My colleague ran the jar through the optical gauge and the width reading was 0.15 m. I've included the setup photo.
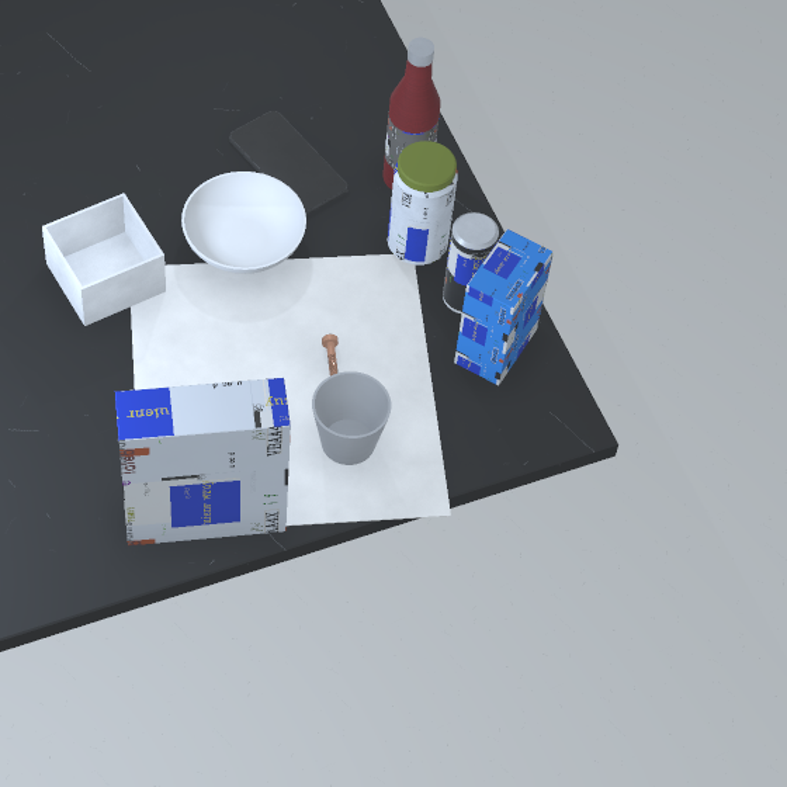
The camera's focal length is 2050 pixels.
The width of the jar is 0.15 m.
